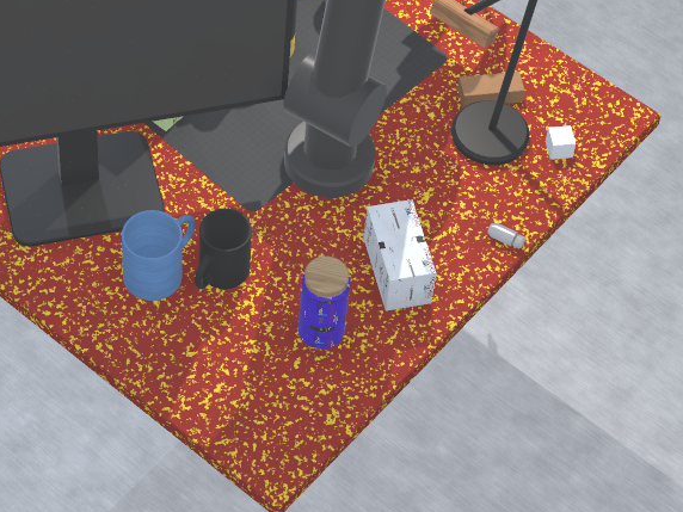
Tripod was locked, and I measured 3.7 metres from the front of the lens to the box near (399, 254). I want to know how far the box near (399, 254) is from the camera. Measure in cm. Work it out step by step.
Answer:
Depth ~ 370.0 cm (as stated)
No estimate is needed, so the answer is 370.0 cm.
